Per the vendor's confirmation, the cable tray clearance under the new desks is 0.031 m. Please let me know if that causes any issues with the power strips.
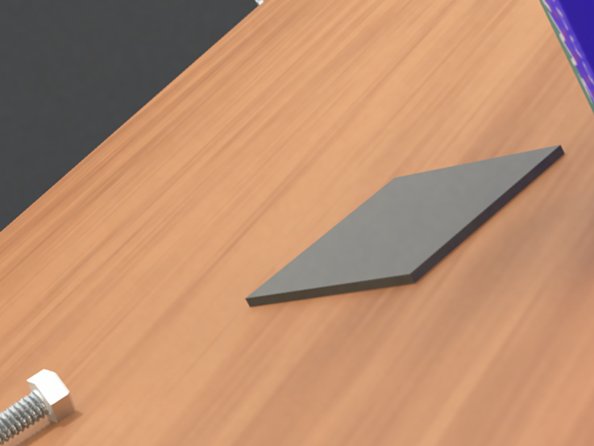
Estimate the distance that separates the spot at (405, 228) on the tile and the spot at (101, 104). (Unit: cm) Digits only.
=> 63.3
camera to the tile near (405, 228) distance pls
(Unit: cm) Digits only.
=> 43.9
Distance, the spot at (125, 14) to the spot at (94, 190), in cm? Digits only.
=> 47.3
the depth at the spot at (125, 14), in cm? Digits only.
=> 109.5
